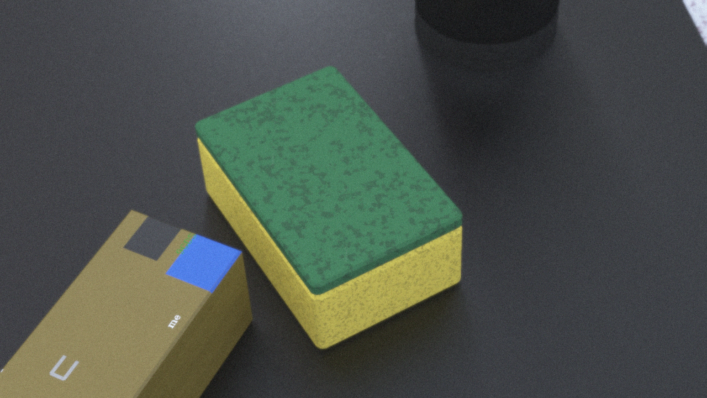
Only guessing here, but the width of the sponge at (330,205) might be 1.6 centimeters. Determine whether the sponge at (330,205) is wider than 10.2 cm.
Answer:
no
